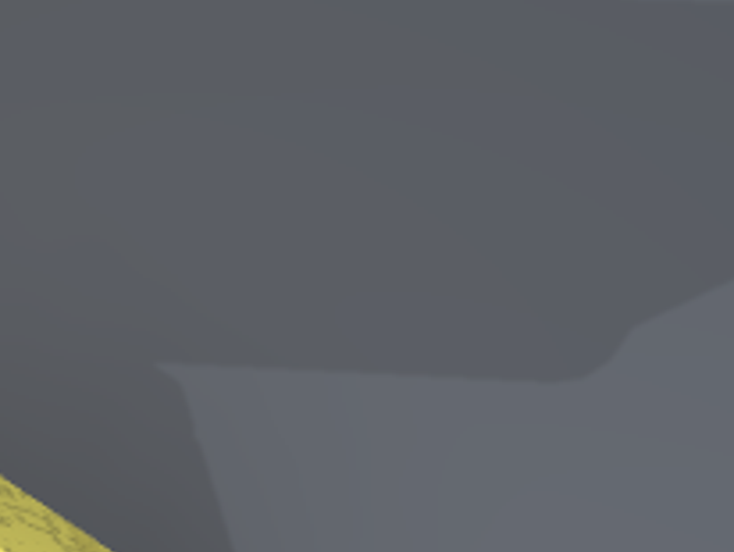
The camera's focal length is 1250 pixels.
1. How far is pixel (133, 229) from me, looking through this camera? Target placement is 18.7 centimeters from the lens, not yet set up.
approx. 16.3 centimeters
